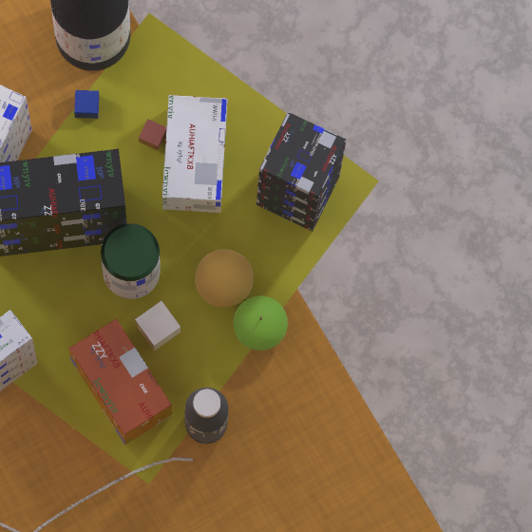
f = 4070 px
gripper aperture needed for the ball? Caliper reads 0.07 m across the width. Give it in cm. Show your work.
Physical size = 7.0 cm (as stated)
No estimate is needed, so the answer is 7.0 cm.
